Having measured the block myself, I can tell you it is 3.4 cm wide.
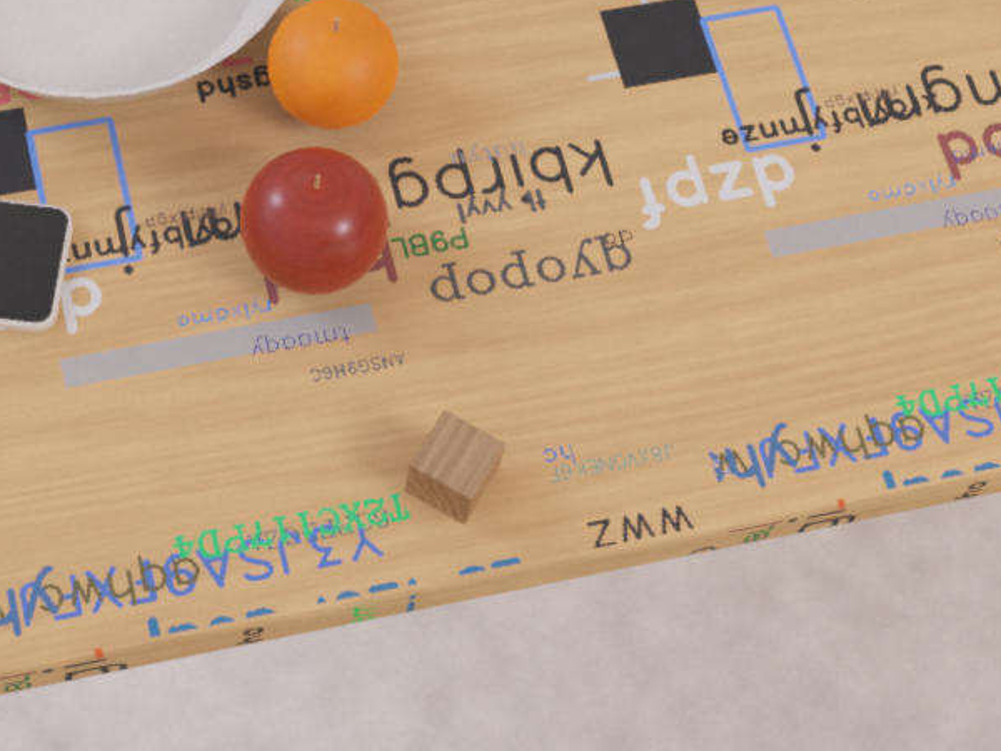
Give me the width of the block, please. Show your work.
Actual size ≈ 3.4 cm (your figure)
So the width is 3.4 cm.
